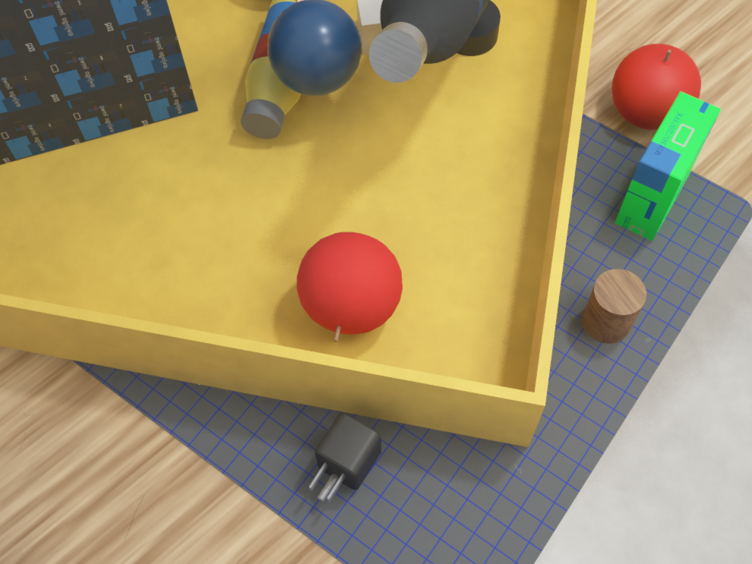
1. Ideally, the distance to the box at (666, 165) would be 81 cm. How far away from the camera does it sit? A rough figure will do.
Around 61 cm
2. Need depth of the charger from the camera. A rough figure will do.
Around 56 cm
